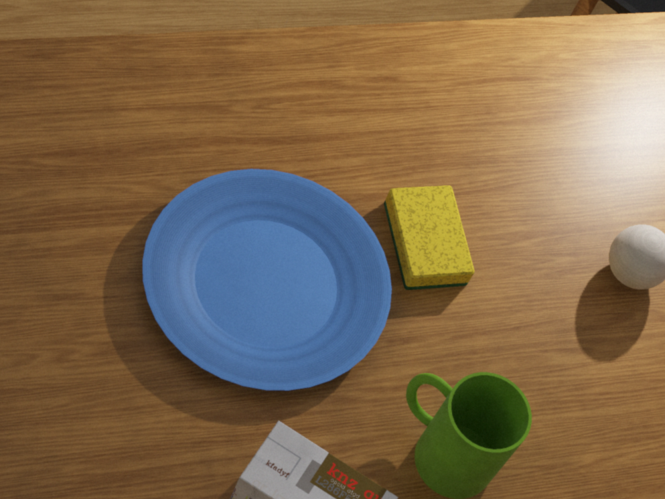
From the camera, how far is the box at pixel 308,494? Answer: 131 cm
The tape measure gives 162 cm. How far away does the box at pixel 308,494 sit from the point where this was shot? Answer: 162 cm
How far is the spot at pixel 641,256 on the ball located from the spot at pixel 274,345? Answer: 48 cm
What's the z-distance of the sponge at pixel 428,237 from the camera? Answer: 189 cm
